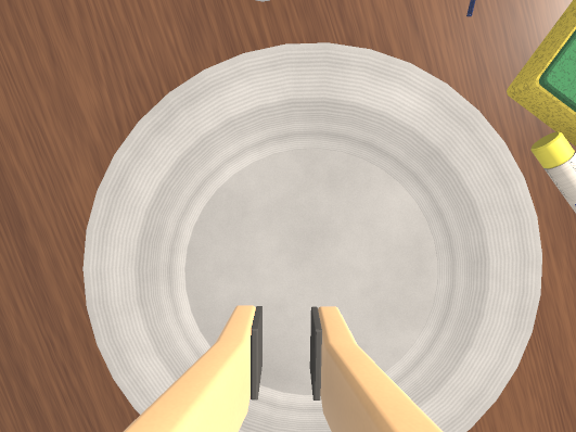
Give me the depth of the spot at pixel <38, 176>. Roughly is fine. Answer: Approximately 25 cm.
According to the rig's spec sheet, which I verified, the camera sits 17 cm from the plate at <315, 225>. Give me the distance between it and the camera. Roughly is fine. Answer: No need to estimate: it's 17 cm.
